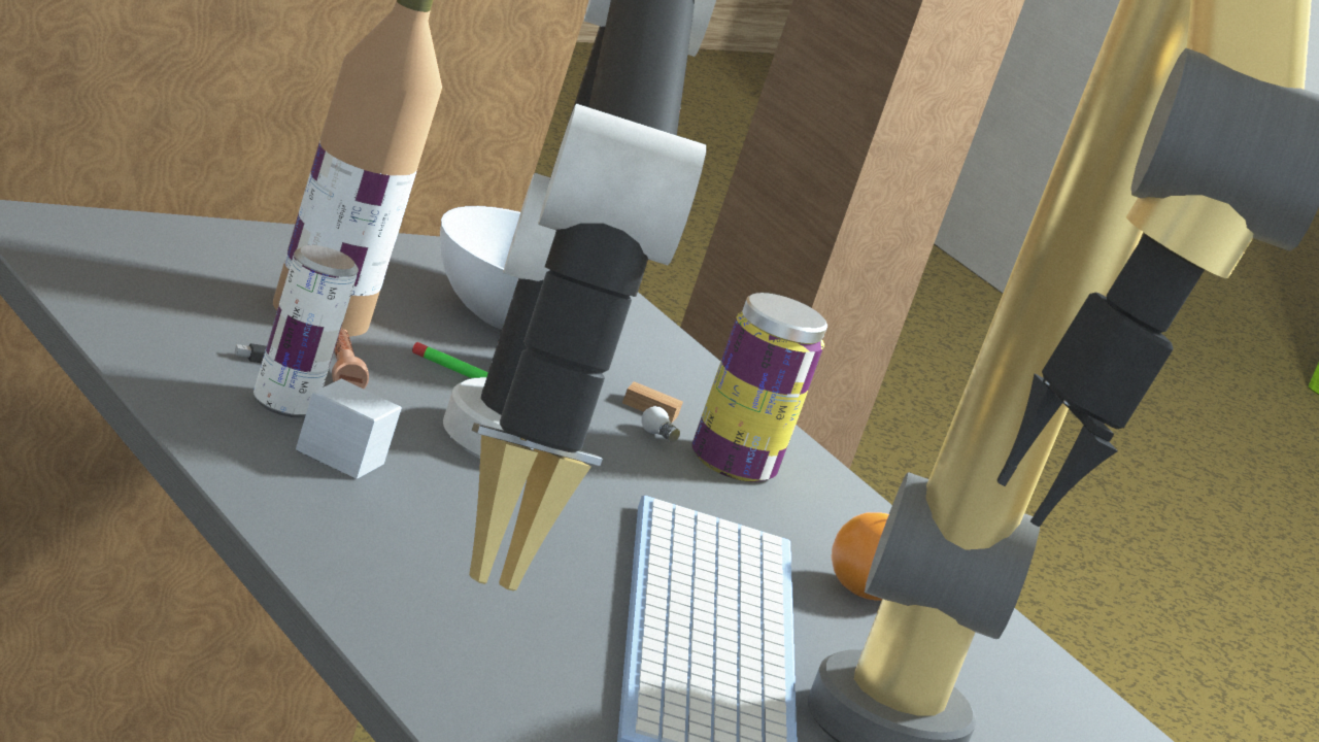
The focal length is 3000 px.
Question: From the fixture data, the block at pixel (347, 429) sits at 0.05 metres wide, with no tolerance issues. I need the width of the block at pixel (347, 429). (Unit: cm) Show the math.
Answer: True size ≈ 5.0 cm (your figure)
Answer: 5.0 cm
